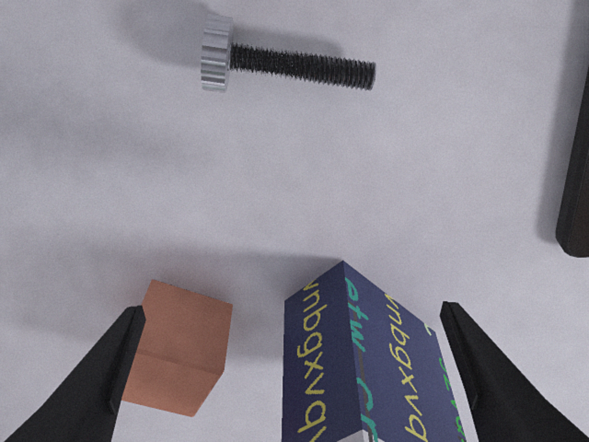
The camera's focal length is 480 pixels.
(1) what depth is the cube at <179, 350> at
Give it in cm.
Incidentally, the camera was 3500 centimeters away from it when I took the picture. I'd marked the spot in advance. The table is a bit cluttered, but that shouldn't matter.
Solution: I think there's been a mix-up: it looks like 17.3 centimeters, not 3500 centimeters.
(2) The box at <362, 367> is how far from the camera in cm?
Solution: around 15 centimeters
